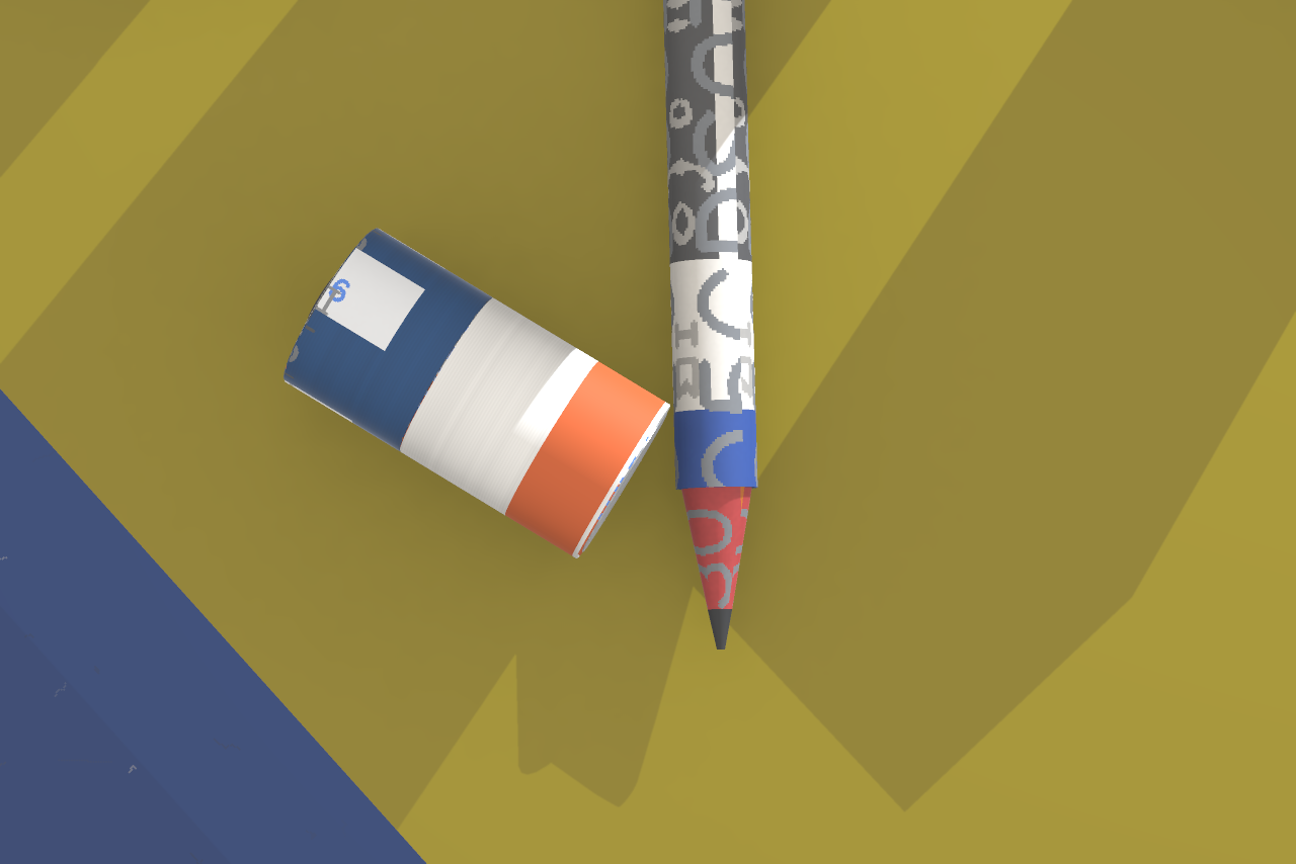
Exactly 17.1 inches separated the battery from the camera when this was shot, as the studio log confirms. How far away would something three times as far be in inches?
51.3 inches

